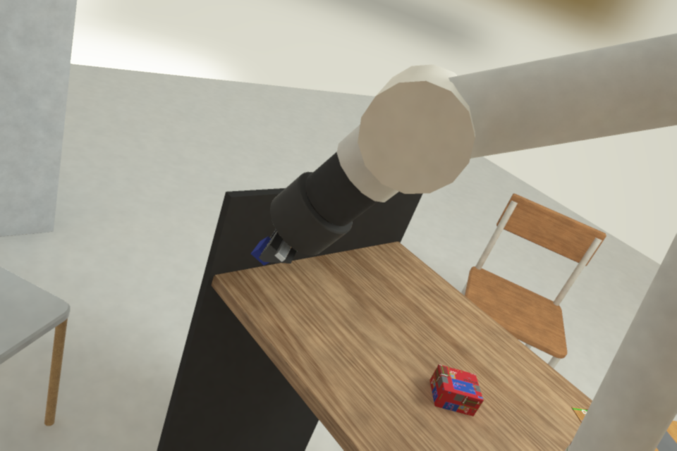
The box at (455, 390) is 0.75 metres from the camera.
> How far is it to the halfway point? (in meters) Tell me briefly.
That comes to 0.375 metres.
